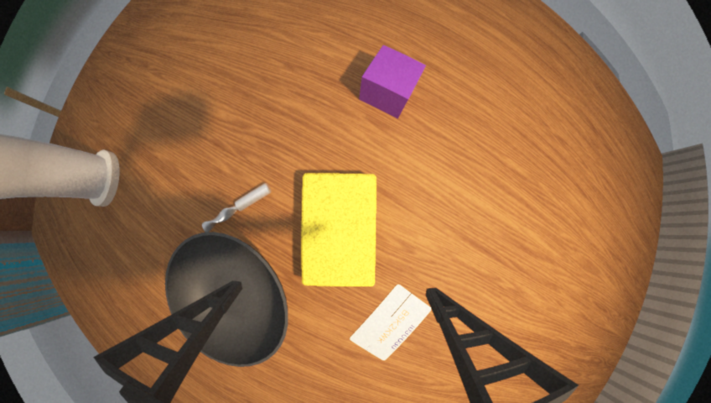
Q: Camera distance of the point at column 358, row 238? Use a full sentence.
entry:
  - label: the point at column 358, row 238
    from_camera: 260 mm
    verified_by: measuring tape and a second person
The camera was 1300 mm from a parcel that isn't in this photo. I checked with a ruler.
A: The point at column 358, row 238 is at a depth of 260 mm.
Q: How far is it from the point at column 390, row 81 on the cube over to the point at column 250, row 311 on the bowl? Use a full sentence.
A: Measured point to point, the point at column 390, row 81 on the cube and the point at column 250, row 311 on the bowl are 333 mm apart.
